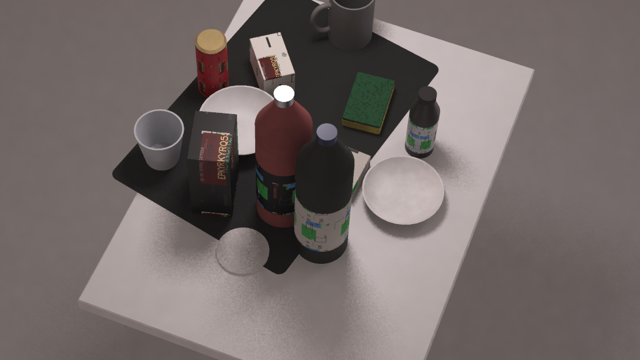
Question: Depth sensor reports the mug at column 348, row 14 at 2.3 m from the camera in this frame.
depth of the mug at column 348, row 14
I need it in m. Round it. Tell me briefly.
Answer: The stated value is 2.3 m.

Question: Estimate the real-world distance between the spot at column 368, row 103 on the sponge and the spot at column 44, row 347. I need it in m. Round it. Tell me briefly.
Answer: It comes to 1 m.

